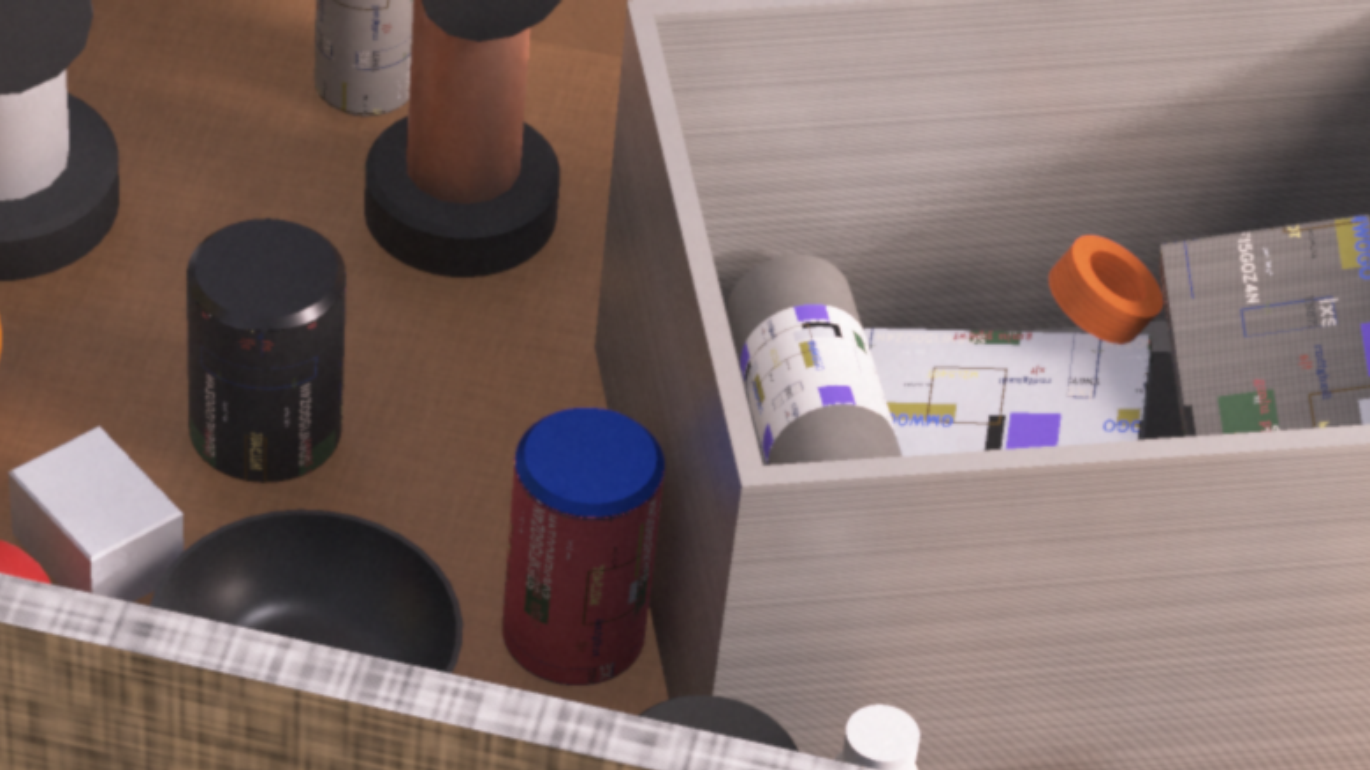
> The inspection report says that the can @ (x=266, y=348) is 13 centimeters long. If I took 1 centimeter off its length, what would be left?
That would be 12 centimeters.
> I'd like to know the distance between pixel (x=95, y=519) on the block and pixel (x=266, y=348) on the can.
It comes to 11 centimeters.
